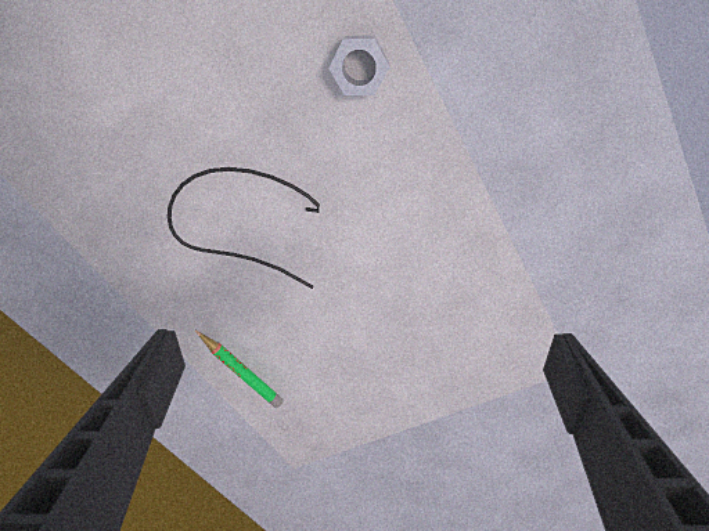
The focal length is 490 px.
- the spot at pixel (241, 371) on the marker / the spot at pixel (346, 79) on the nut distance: 33 cm
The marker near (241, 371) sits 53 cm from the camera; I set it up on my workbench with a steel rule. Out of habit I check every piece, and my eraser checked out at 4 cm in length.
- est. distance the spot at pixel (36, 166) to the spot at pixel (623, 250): 53 cm
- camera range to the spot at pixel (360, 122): 39 cm
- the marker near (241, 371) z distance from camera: 53 cm
